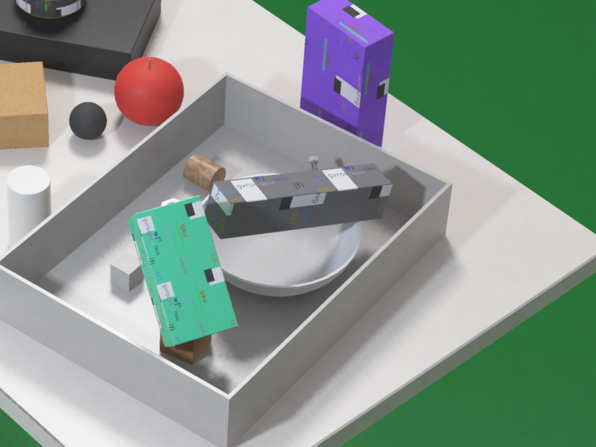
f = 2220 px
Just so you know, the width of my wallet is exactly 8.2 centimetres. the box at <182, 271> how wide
About 8 centimetres
